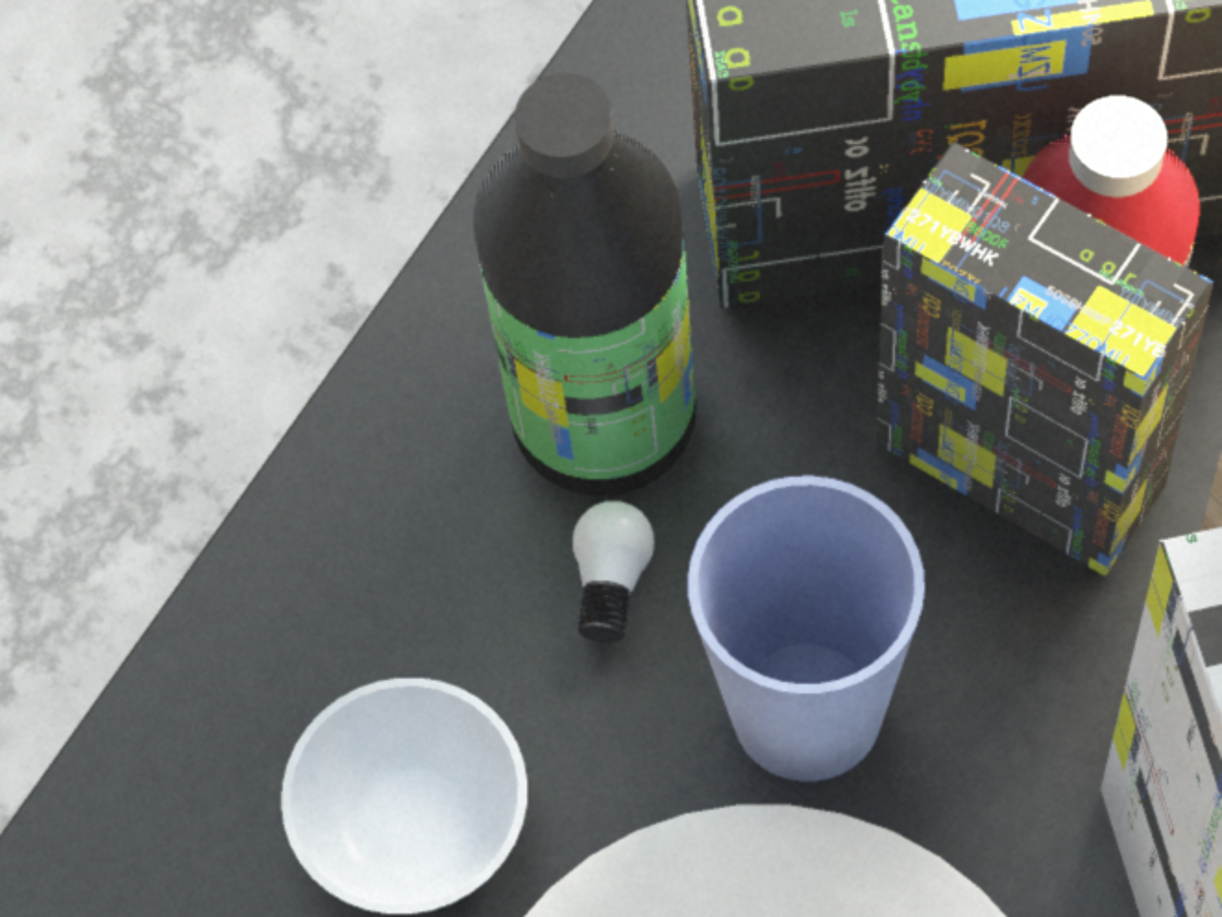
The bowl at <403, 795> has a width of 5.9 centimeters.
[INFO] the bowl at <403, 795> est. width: 5.9 centimeters
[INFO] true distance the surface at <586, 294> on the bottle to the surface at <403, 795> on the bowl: 14.4 centimeters
